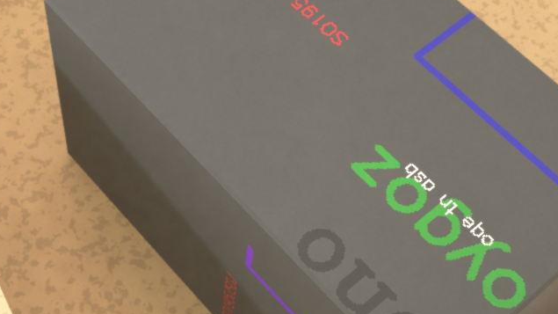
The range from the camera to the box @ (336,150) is 23.7 centimeters.
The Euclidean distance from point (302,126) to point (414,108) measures 2.5 centimeters.
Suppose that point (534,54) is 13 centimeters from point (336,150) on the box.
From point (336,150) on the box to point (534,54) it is 13 centimeters.
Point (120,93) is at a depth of 25.4 centimeters.
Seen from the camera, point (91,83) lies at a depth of 26.6 centimeters.
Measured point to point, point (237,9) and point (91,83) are 3.9 centimeters apart.
